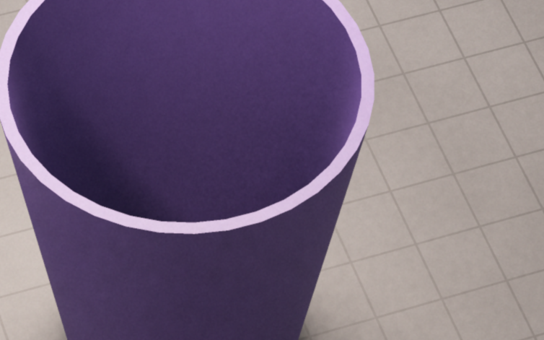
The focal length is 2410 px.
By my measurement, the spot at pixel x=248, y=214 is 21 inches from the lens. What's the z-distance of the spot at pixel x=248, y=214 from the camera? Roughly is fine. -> 21 inches
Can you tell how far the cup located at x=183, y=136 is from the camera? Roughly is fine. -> 25 inches
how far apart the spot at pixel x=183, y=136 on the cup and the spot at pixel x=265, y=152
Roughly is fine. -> 1 inch
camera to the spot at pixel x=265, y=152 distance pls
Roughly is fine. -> 24 inches
